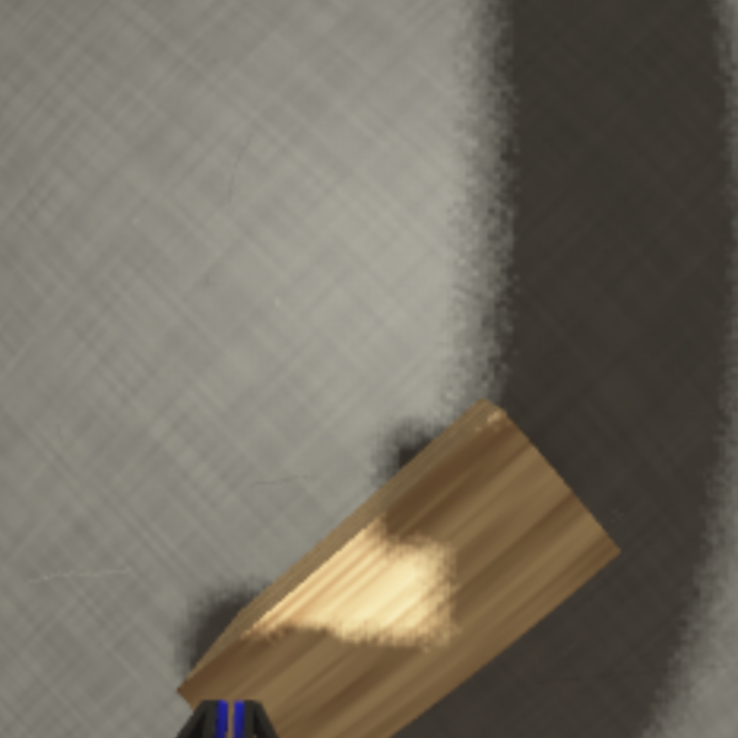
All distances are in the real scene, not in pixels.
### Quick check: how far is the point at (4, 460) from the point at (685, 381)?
about 25.7 cm

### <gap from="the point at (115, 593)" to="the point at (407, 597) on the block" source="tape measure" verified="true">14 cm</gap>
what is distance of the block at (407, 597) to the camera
about 18.9 cm

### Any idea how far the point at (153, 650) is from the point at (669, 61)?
about 29.8 cm

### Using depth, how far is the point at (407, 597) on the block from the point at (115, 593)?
14 cm

